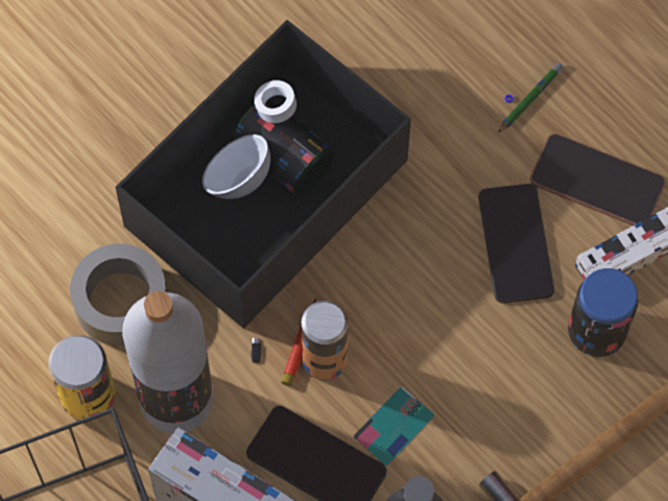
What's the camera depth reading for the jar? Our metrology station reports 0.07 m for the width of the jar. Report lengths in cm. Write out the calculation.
True size = 7.0 cm (given)
Edge pixels: (574, 302), (632, 322)
Apparent size = √((632 - 574)² + (322 - 302)²) = 61 px
Focal length ≈ 2160 px
Depth = focal length · true size / apparent size = 2160 · 7.0 / 61 = 247.9 cm
